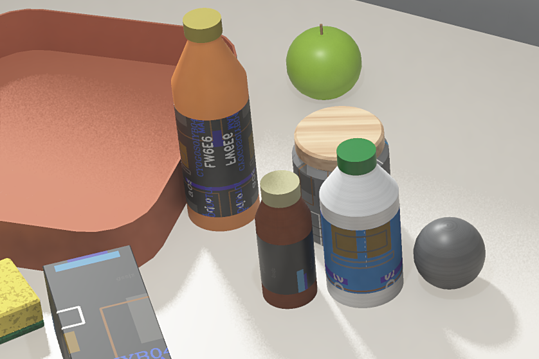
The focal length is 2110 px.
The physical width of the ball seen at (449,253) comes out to 0.2 feet.
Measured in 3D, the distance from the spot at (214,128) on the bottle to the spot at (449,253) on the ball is 0.7 feet.
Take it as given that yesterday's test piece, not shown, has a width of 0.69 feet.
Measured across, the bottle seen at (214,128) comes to 0.2 feet.
